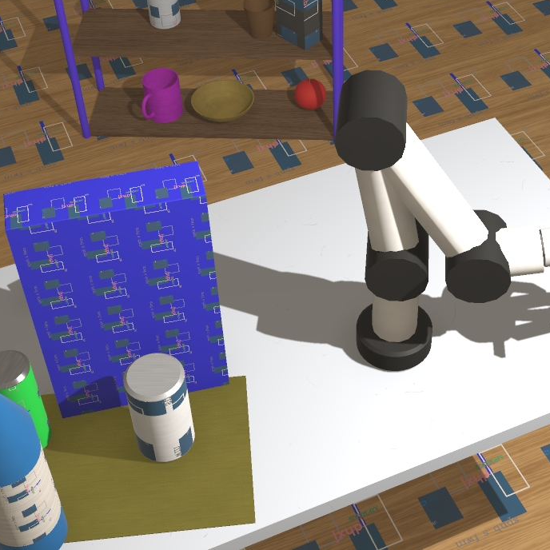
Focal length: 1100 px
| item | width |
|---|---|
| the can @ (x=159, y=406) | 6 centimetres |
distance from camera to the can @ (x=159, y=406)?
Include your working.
Physical span ≈ 6.0 cm (as stated)
Edges: (130, 414), (188, 400)
Span in pixels = √((188 - 130)² + (414 - 400)²) = 60 px
Distance = focal length × physical span / span in pixels = 1100 × 6.0 / 60 = 110.0 cm
